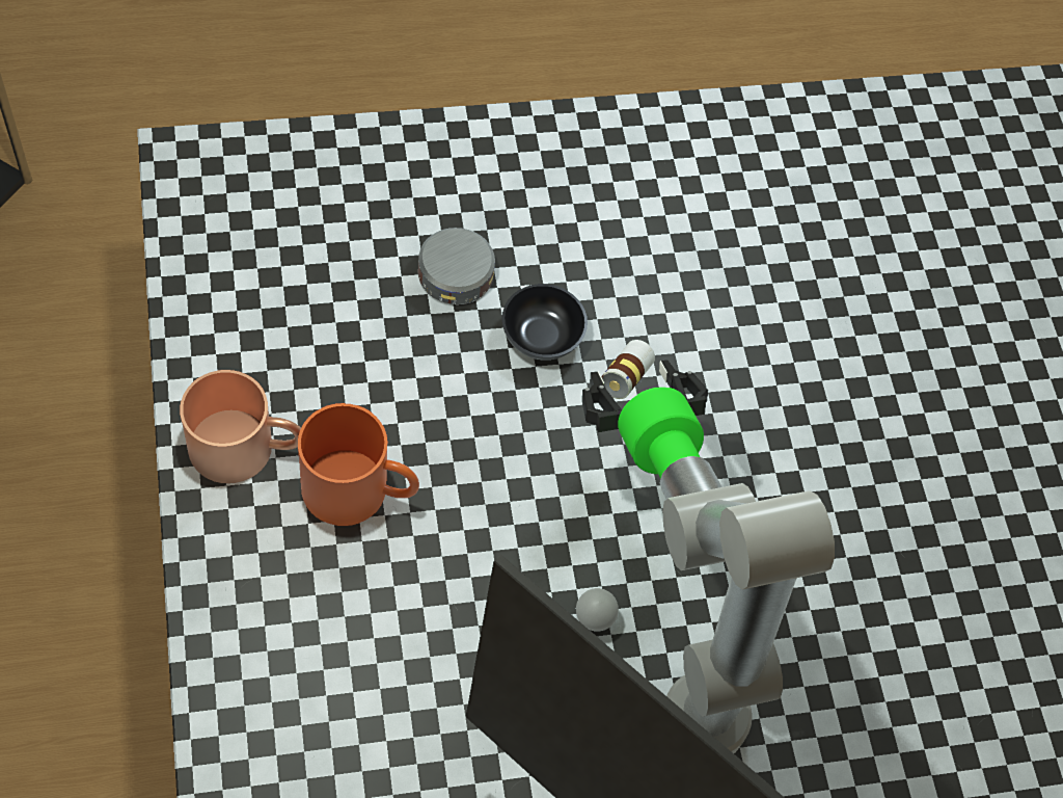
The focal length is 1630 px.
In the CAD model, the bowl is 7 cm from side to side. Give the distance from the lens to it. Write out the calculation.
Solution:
Real span ≈ 7.0 cm (from the question)
Edge pixels: (515, 292), (572, 349)
Span in pixels = √((572 − 515)² + (349 − 292)²) = 81 px
Distance = focal length × real span / span in pixels = 1630 × 7.0 / 81 = 140.9 cm
